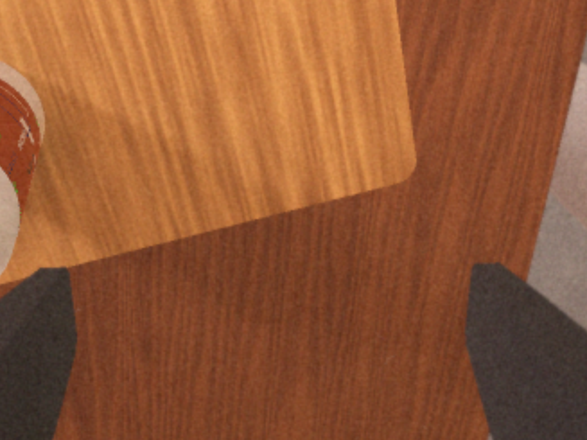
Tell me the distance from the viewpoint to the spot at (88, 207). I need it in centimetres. Approximately 29.9 cm
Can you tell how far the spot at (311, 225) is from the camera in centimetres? Approximately 32 cm
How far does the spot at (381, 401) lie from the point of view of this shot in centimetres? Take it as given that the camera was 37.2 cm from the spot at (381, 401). 37.2 cm
